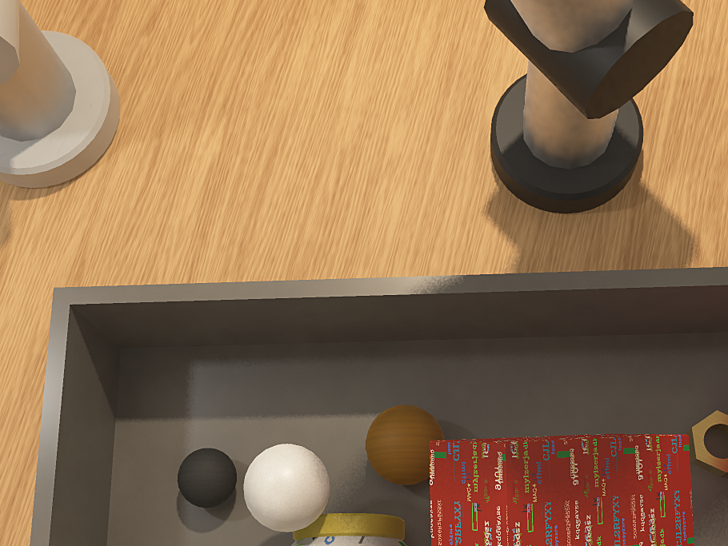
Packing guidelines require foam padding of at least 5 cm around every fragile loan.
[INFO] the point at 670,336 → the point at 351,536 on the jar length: 28.8 cm
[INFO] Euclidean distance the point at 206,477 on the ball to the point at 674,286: 34.8 cm
